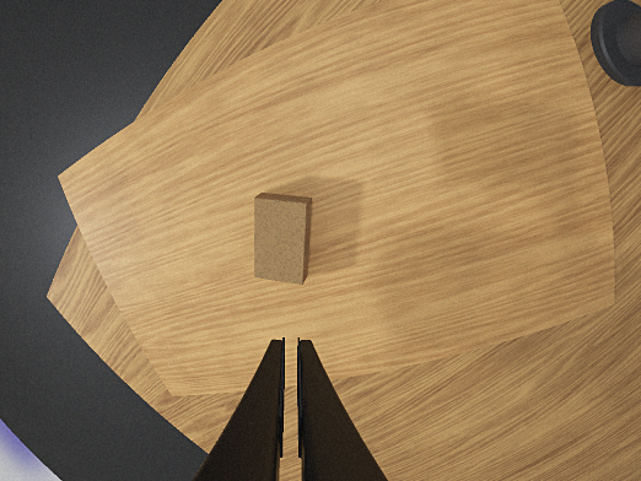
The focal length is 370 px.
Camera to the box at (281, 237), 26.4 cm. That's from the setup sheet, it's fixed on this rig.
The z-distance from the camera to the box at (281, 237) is 26.4 cm.
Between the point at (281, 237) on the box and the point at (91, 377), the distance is 146.4 cm.
